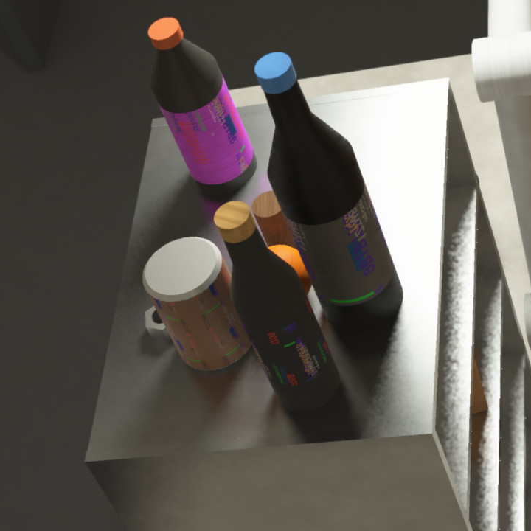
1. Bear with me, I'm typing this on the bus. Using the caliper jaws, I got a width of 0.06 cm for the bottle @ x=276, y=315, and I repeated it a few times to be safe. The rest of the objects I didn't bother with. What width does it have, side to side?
0.06 cm can't be right. It looks like about 0.06 metres.
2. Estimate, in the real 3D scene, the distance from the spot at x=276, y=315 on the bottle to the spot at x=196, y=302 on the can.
0.11 metres
